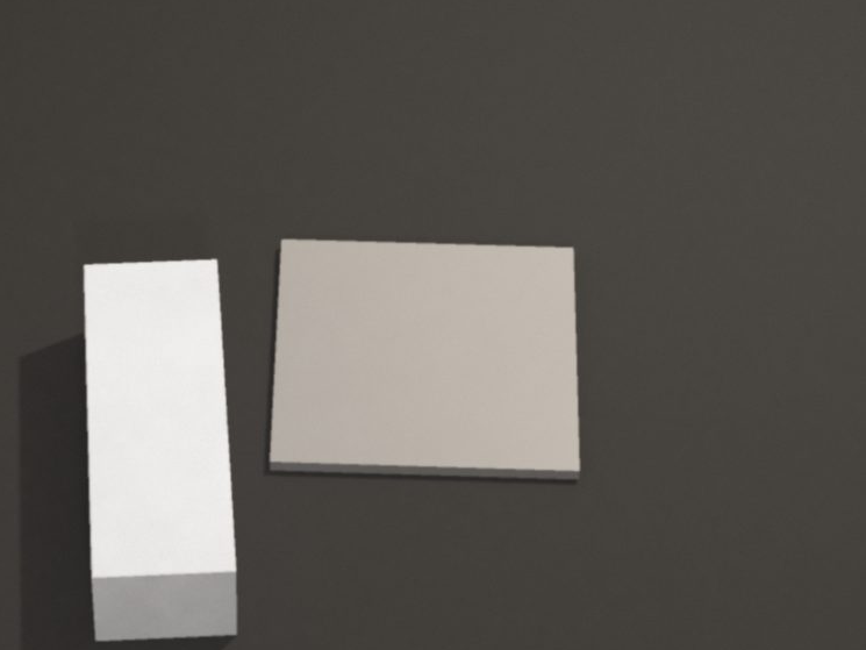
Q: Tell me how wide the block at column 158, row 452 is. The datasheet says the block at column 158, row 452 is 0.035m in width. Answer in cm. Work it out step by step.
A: Real size ≈ 3.5 cm (given)
So the width is 3.5 cm.
